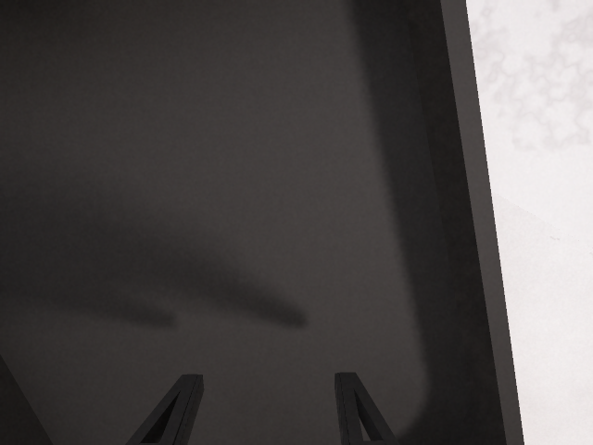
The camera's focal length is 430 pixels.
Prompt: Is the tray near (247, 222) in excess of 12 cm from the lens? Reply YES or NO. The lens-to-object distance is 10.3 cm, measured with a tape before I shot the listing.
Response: NO

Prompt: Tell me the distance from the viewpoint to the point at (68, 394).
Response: About 12.1 cm

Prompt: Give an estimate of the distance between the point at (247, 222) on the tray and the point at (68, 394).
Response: About 7.4 cm

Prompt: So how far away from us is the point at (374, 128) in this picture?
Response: About 9.5 cm

